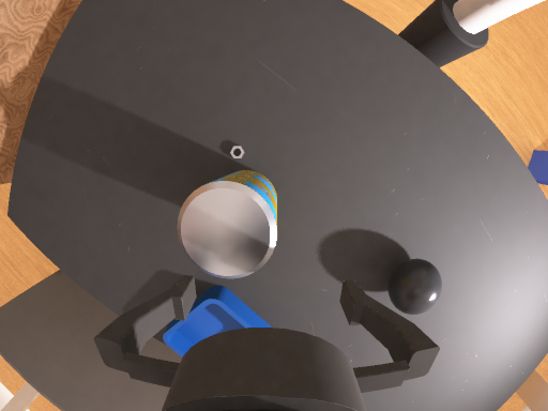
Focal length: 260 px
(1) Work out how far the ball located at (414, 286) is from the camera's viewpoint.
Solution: Approximately 23.3 cm.
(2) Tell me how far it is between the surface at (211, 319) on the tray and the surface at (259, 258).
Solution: That's roughly 19.8 cm.
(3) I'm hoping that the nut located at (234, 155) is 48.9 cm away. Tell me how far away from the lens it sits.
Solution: Around 26.1 cm.
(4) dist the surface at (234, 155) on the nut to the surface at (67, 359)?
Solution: Around 56.7 cm.
